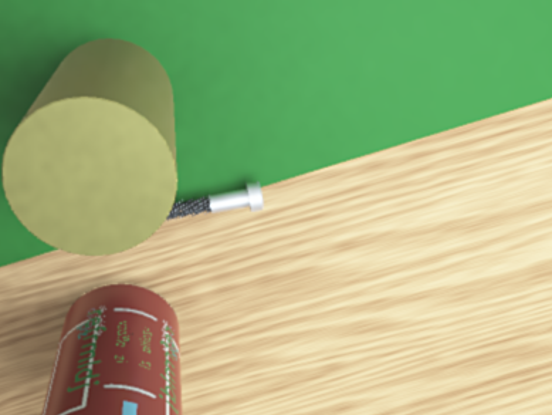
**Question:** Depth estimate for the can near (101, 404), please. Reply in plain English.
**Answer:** Estimated at 19.8 cm.

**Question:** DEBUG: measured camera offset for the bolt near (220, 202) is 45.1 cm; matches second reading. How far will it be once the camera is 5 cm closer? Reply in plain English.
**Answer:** That comes to 40.1 cm.

